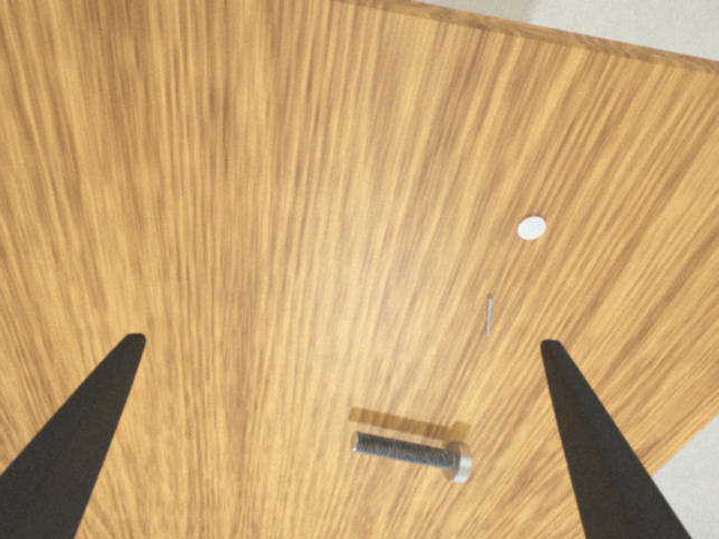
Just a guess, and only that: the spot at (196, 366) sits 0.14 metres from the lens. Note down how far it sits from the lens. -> 0.441 metres
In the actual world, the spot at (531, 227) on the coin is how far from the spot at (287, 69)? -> 0.189 metres
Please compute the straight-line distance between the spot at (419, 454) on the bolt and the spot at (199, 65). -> 0.386 metres
